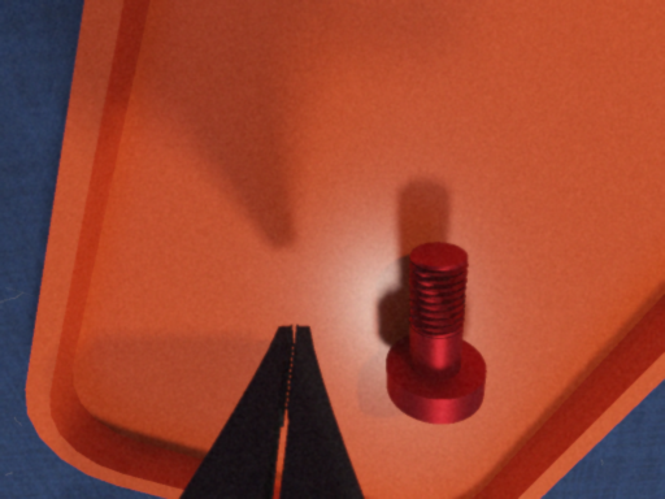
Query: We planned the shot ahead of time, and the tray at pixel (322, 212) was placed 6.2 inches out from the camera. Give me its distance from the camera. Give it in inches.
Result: 6.2 inches.
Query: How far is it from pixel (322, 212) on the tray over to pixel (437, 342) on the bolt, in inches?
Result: Around 2.4 inches.
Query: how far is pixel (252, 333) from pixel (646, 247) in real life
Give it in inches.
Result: Around 6.3 inches.
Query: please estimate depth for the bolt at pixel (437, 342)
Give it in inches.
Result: Around 5.9 inches.
